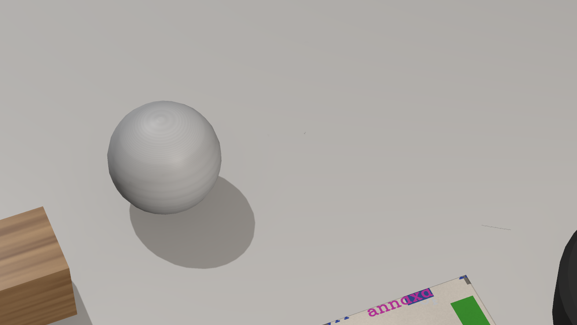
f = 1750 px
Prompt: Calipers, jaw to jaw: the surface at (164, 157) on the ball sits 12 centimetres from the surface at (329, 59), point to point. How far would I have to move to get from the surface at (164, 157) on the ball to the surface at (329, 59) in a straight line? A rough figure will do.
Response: Going straight from the surface at (164, 157) on the ball to the surface at (329, 59) covers 12 centimetres.

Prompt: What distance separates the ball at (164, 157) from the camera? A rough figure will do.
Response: The ball at (164, 157) has a depth from the camera of 68 centimetres.

